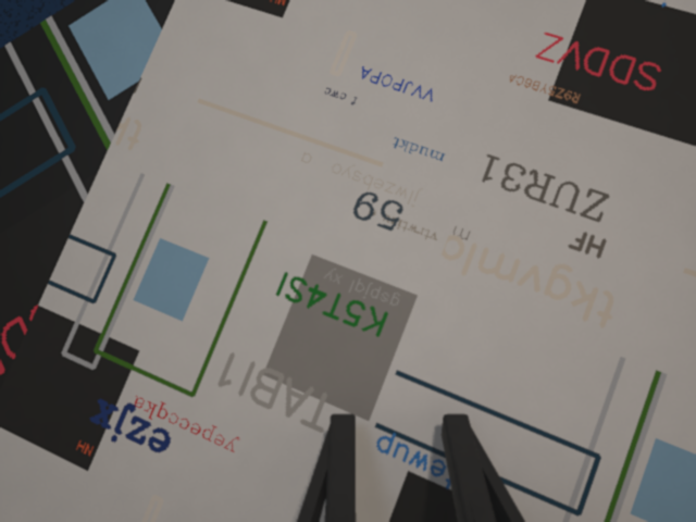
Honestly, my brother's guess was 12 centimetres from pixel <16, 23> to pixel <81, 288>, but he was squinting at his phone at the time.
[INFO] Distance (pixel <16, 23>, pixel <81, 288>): 8.4 centimetres
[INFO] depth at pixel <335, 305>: 13.1 centimetres
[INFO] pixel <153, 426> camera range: 13.3 centimetres
